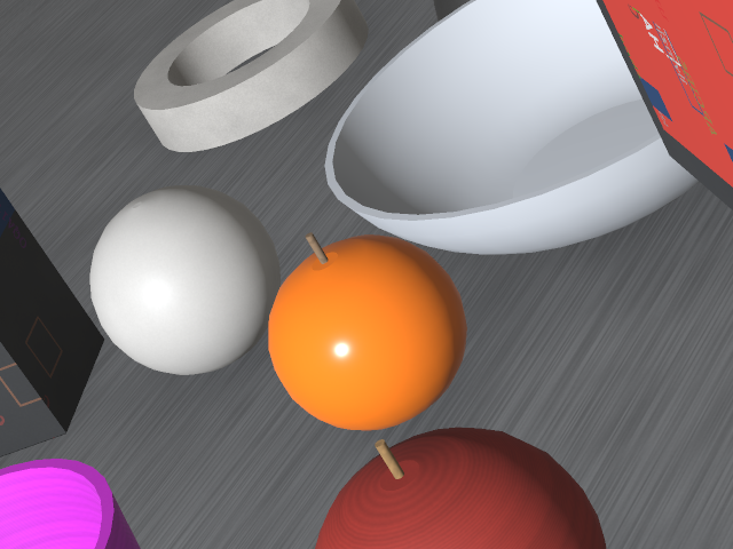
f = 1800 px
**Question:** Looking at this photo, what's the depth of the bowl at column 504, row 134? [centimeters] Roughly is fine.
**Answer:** Its depth is about 67 centimetres.

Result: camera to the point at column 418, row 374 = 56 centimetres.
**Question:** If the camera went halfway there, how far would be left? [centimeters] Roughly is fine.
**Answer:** Going by the figure you gave, it's 28 centimetres.

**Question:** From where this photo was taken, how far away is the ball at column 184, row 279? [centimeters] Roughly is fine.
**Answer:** It's 63 centimetres away.

